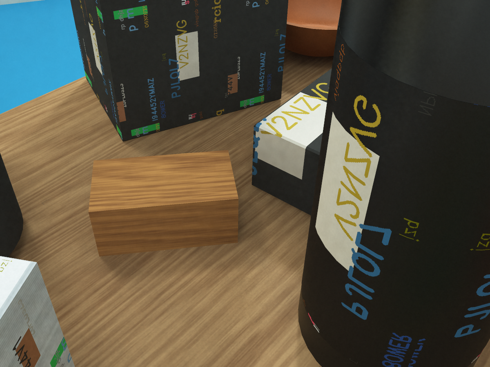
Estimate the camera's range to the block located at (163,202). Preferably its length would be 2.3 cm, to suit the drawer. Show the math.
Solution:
True size ≈ 5.6 cm
Endpoints: (88, 209), (237, 196)
Apparent size = √((237 − 88)² + (209 − 196)²) = 150 px
Focal length ≈ 530 px
Distance from the camera = focal length × true size ÷ apparent size = 530 × 5.6 ÷ 150 = 19.8 cm
